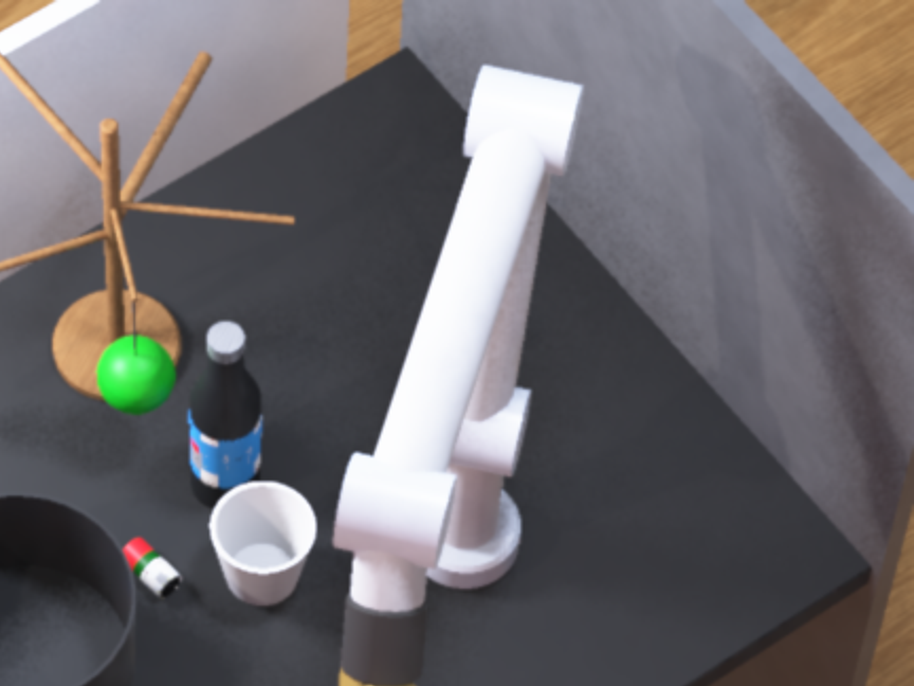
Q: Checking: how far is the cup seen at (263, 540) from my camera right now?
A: 3.87 m
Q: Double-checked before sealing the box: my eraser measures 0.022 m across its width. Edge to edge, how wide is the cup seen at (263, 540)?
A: 0.08 m
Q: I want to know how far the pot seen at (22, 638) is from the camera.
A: 3.83 m
